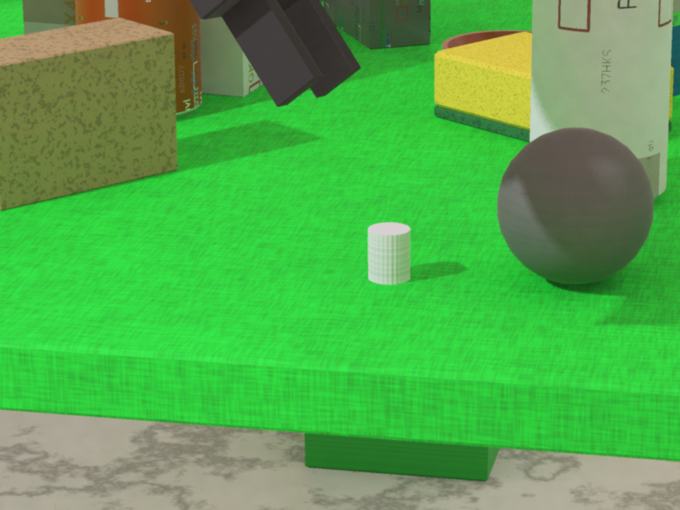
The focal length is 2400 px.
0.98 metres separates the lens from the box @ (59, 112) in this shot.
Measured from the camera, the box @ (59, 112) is 0.98 metres away.
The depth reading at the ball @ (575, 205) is 0.849 metres.
